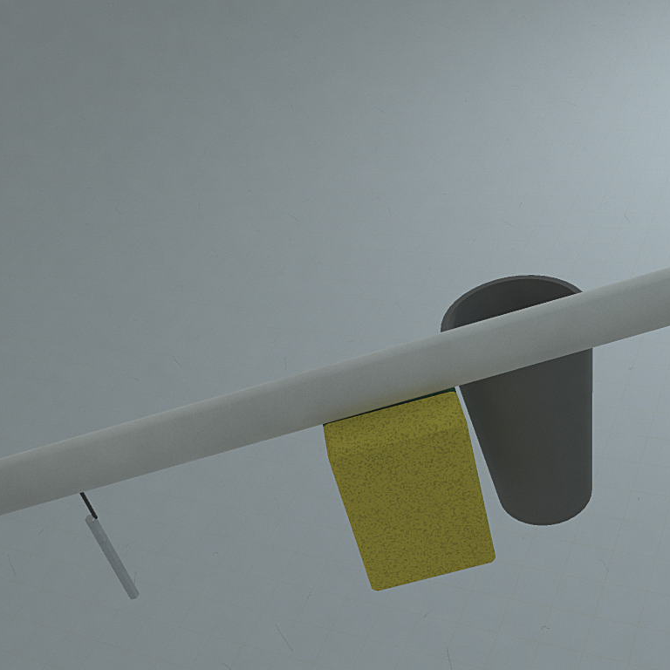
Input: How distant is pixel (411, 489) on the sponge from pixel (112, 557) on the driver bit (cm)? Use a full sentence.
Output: The distance from pixel (112, 557) on the driver bit to pixel (411, 489) on the sponge is 14 cm.
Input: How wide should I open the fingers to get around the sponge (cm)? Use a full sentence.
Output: The physical width of the sponge comes out to 5.7 cm.
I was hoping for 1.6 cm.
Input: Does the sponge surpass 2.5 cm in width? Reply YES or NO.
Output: YES
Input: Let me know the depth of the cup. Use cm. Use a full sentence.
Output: Seen from the camera, the cup lies at a depth of 43 cm.
